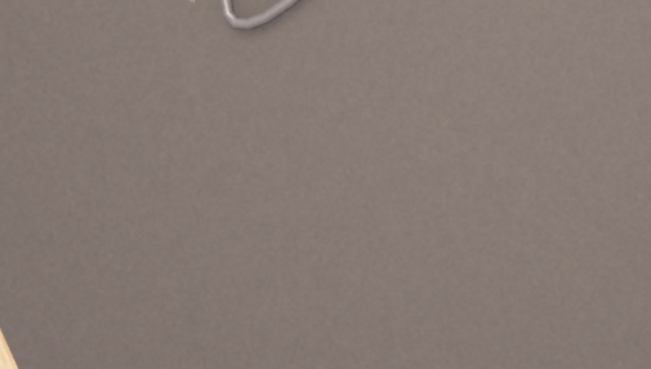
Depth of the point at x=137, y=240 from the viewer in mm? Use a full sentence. The depth of the point at x=137, y=240 is 376 millimetres.
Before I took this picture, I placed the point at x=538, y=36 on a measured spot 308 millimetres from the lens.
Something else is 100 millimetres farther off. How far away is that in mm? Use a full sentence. Going by the figure you gave, it's 408 millimetres.
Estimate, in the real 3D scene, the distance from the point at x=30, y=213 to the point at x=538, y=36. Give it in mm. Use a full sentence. The direct distance between the point at x=30, y=213 and the point at x=538, y=36 works out to 228 millimetres.
